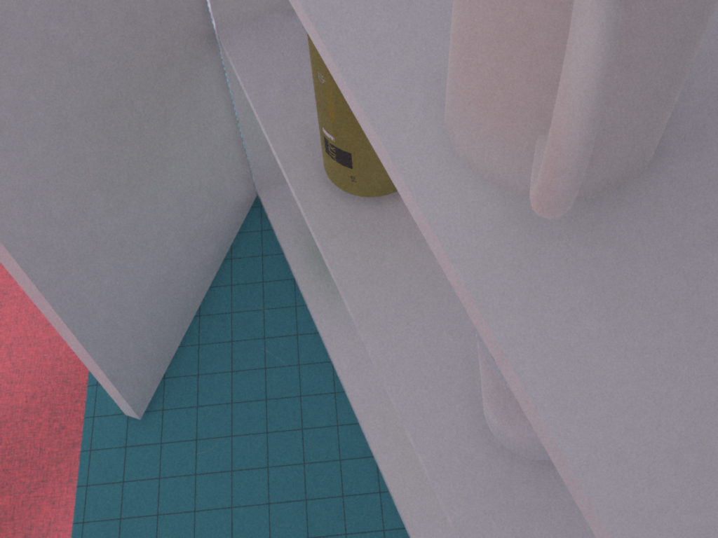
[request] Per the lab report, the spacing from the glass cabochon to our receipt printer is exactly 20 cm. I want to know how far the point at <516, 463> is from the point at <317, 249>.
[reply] approx. 35.8 cm
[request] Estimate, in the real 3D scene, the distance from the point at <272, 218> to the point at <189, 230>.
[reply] approx. 11.6 cm
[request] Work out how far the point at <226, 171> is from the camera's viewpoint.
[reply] approx. 67.2 cm
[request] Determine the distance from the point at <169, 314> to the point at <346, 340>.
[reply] approx. 15 cm
